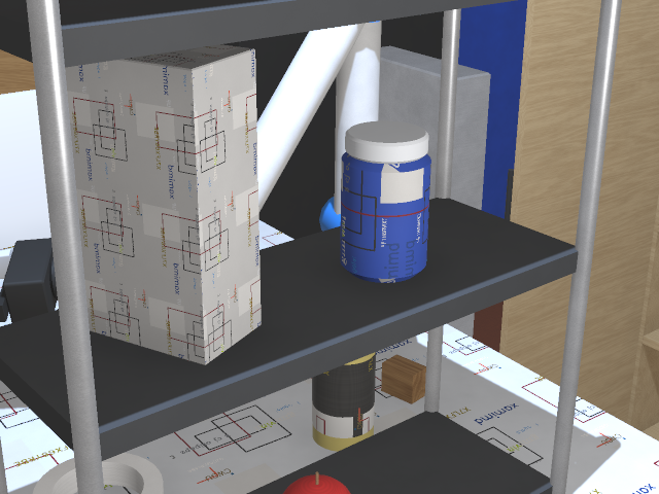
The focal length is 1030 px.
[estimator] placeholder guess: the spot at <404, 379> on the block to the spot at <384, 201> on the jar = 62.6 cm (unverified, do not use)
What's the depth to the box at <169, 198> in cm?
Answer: 59.9 cm
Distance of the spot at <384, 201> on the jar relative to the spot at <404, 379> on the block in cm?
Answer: 36.5 cm
